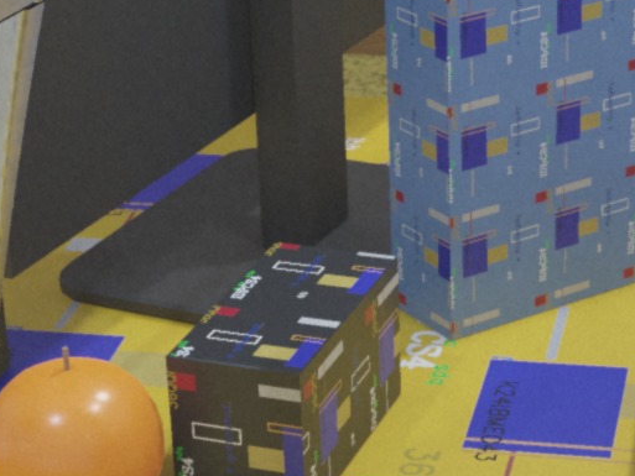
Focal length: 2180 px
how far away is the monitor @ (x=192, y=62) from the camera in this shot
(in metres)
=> The monitor @ (x=192, y=62) sits 1.091 m from the camera.
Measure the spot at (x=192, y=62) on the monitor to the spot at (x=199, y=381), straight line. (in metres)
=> As the crow flies, the spot at (x=192, y=62) on the monitor to the spot at (x=199, y=381) is 0.221 m.
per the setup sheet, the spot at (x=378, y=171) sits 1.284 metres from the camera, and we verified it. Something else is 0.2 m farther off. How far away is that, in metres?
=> It works out to 1.484 m.
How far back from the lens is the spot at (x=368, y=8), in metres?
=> Measured from the camera, the spot at (x=368, y=8) is 1.265 m away.
